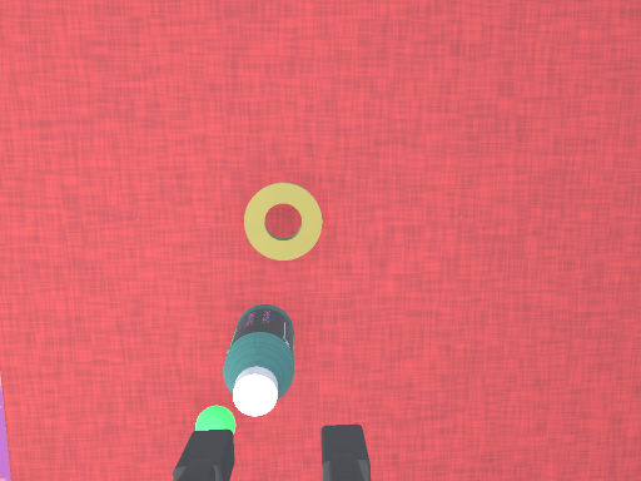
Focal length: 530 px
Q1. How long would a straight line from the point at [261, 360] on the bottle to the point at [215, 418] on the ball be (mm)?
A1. 125 millimetres

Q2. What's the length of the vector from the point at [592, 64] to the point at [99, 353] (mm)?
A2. 508 millimetres

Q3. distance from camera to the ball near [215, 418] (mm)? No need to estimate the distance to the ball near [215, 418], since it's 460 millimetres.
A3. 460 millimetres

